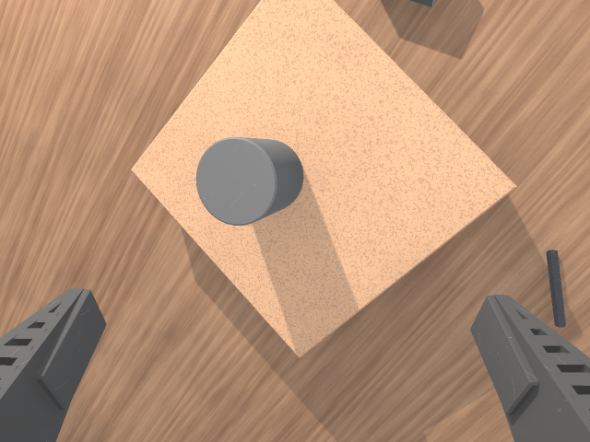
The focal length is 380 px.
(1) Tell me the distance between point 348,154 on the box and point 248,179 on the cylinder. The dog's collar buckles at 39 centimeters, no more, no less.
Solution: 5 centimeters.
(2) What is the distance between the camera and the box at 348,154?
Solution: 16.7 centimeters.
